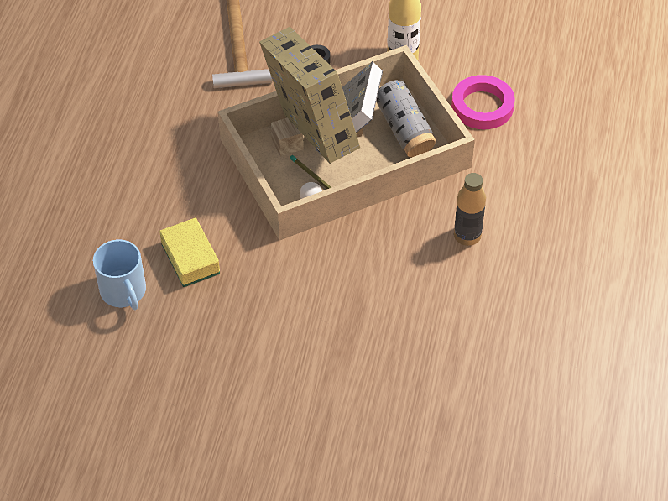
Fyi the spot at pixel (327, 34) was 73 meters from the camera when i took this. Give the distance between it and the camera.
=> Roughly 2.85 meters. The 73 meters figure must have the wrong number or unit.
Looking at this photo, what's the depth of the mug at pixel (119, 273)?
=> About 2.5 meters from the camera.
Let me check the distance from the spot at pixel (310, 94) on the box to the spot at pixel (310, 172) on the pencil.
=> The distance is about 0.23 meters.
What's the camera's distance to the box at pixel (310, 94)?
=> It's about 2.44 meters away.
